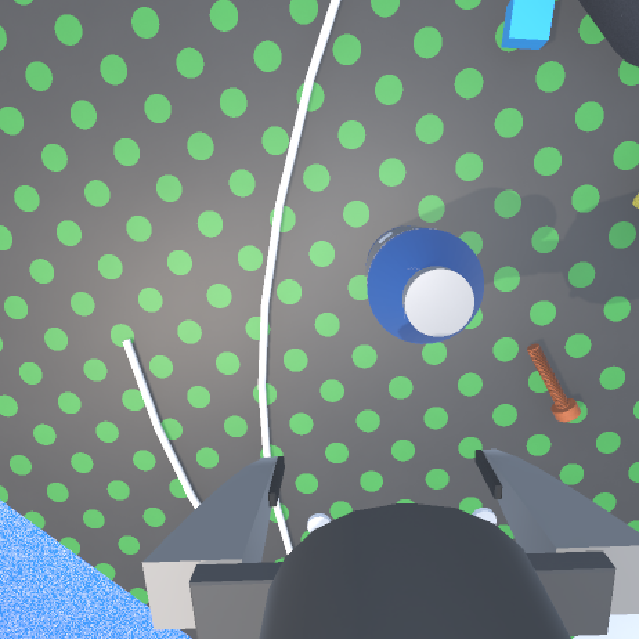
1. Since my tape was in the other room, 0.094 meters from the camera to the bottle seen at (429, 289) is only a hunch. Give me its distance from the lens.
Roughly 0.196 meters.
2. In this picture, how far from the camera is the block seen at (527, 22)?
Roughly 0.285 meters.
